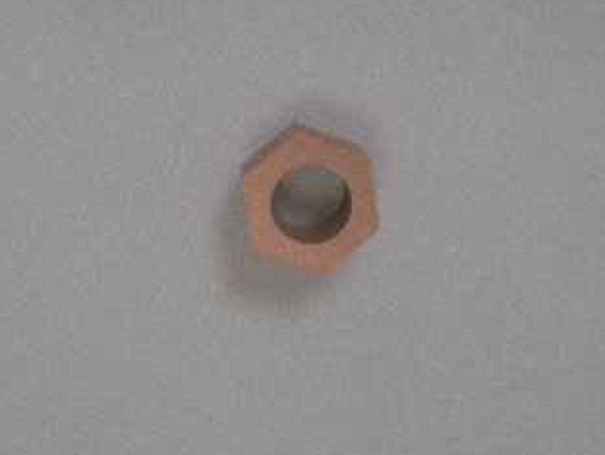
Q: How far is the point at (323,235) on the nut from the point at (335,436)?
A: 2.5 inches
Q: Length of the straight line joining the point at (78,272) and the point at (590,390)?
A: 5.7 inches
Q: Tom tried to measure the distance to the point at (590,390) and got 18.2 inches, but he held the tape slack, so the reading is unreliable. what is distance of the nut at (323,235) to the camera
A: 9.5 inches
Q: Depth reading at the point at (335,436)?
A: 10.6 inches
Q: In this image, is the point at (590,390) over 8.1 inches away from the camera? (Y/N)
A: Y
